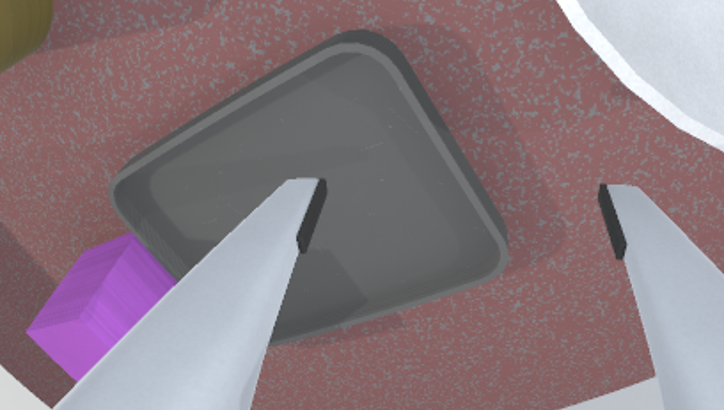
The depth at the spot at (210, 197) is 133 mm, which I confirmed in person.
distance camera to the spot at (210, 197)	133 mm
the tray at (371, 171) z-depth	119 mm
